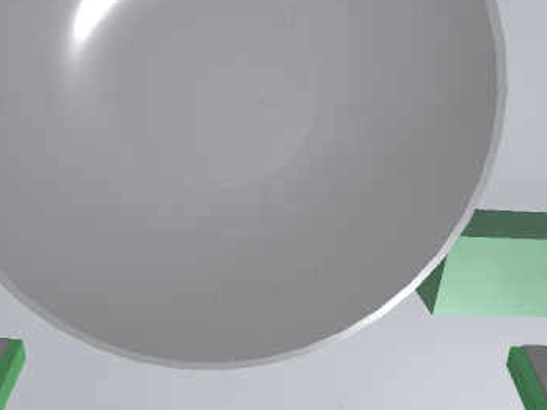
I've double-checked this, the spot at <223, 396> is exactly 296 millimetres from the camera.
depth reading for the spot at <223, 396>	296 millimetres
